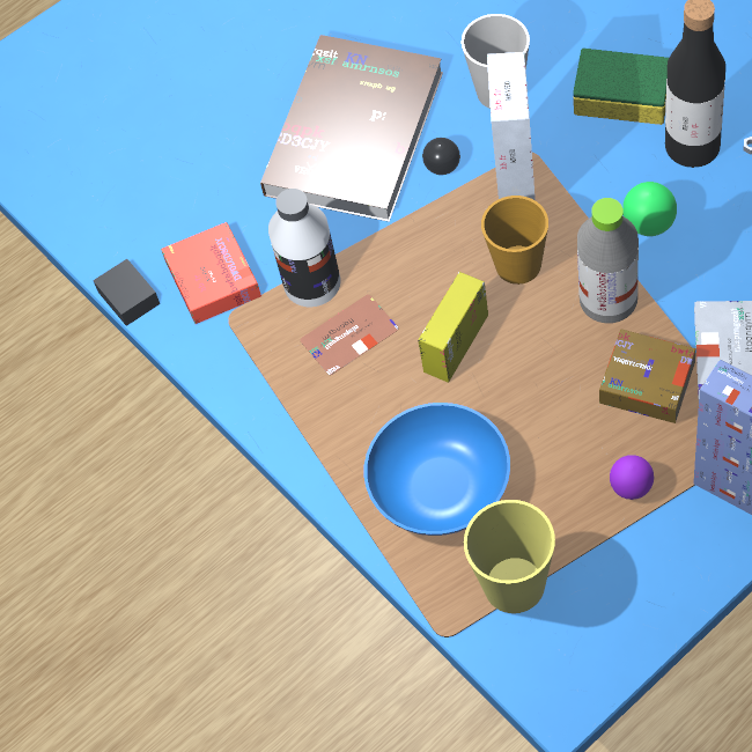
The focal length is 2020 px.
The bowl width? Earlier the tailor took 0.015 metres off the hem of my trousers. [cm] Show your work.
Distance from the camera ≈ 194.1 cm
Opposite edges: (381, 513), (491, 421)
Apparent size = √((491 - 381)² + (513 - 421)²) = 143 px
Real size = distance from the camera · apparent size / focal length = 194.1 · 143 / 2020 = 13.7 cm
